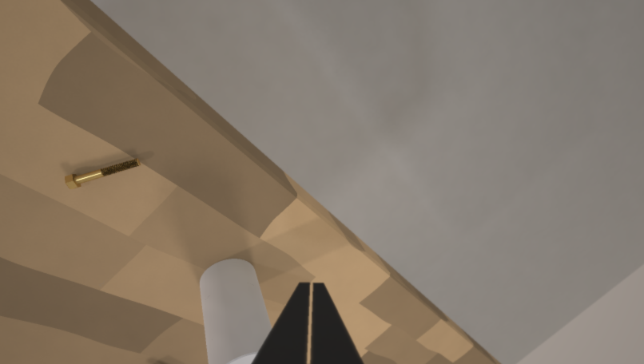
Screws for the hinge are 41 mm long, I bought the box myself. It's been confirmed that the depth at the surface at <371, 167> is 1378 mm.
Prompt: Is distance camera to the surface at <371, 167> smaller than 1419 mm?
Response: Yes

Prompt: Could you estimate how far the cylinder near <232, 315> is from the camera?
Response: 175 mm

